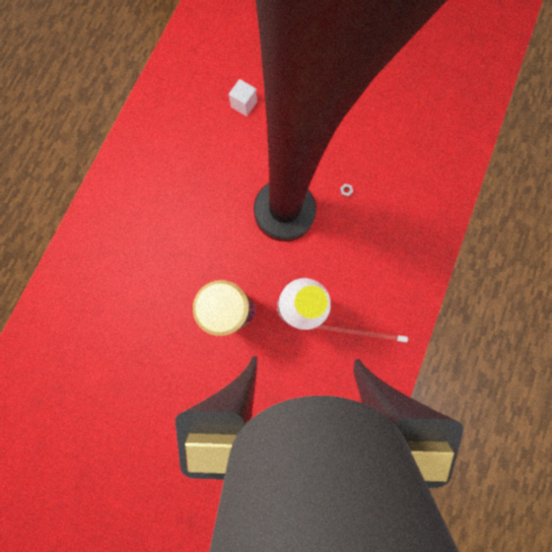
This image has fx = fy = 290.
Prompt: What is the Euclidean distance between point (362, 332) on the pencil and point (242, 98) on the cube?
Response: 37.6 cm

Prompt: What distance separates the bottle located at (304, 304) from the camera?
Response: 25.8 cm

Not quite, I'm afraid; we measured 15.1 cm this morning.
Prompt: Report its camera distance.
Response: 15.1 cm

